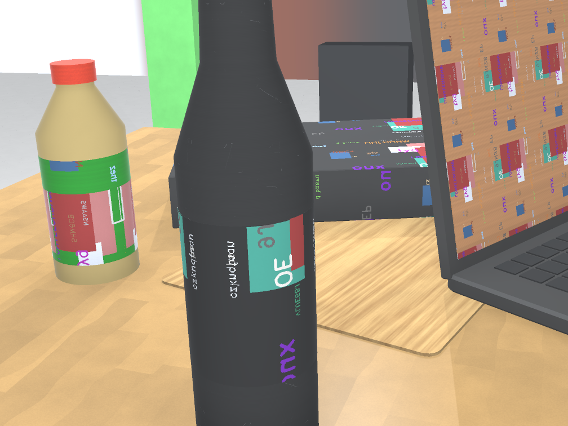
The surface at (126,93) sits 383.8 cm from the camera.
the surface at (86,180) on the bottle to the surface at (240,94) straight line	18.5 cm
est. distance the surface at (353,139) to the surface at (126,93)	344.8 cm
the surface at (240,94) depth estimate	22.6 cm
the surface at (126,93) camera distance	383.8 cm
